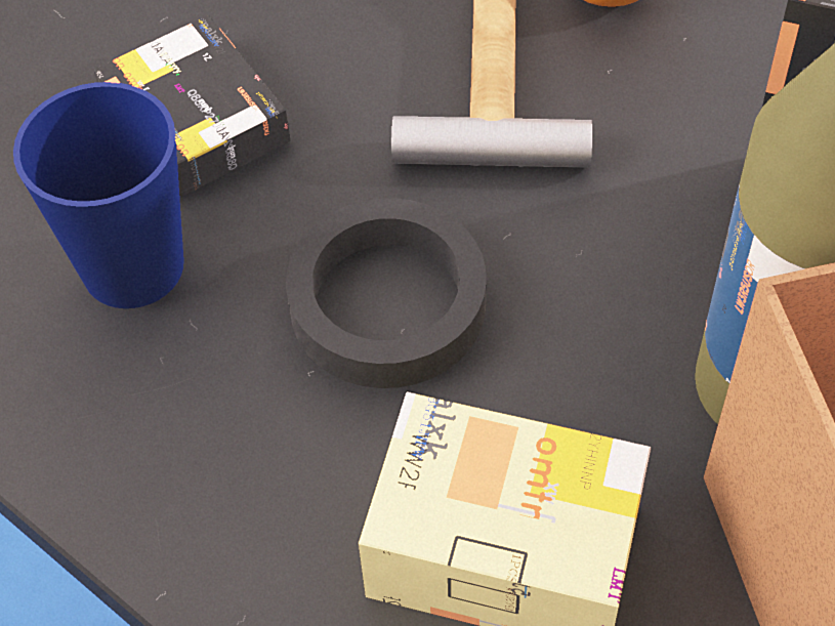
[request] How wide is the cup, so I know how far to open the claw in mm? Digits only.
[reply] 72
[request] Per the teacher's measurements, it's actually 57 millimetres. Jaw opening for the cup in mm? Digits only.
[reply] 57
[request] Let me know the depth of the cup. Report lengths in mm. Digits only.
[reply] 623
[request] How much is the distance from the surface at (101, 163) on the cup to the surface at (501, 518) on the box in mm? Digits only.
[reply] 230
